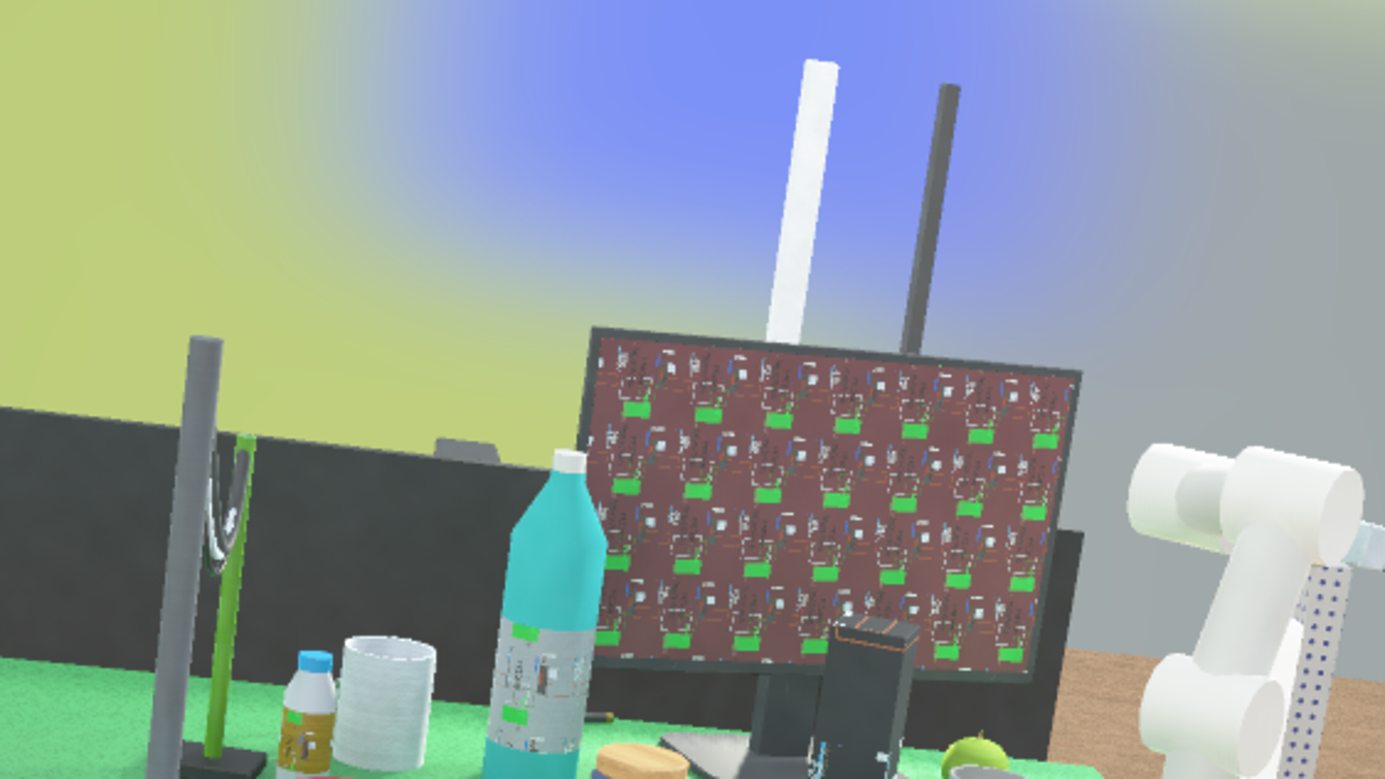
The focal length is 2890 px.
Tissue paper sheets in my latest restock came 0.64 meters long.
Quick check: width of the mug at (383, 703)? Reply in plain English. The mug at (383, 703) measures 0.08 meters across.
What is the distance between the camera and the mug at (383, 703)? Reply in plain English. The mug at (383, 703) has a depth from the camera of 2.64 meters.
